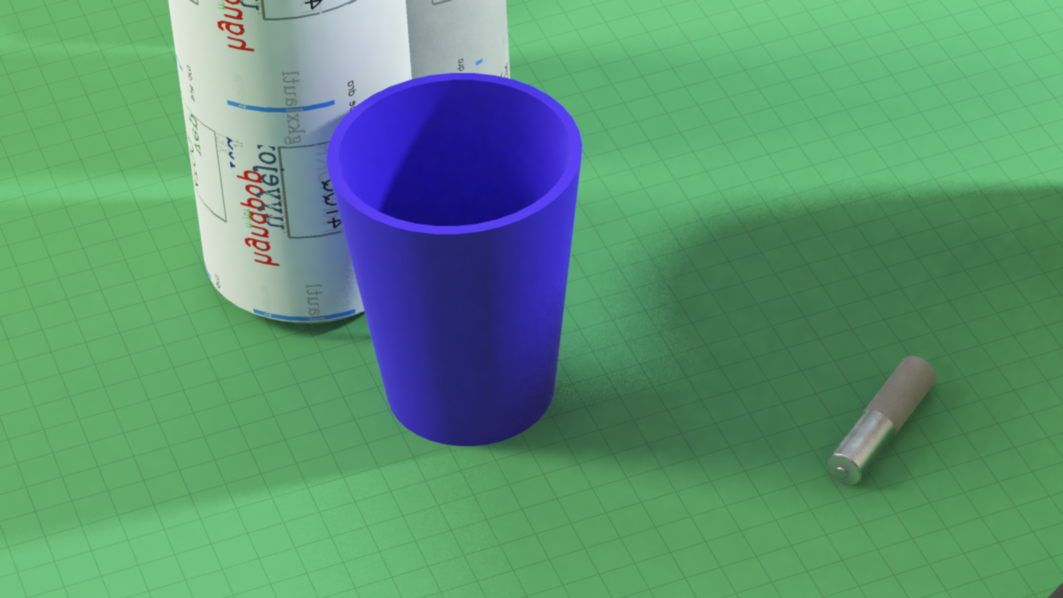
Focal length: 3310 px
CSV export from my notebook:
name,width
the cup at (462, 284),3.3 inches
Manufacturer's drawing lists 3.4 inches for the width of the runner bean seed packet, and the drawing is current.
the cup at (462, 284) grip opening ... 3.3 inches
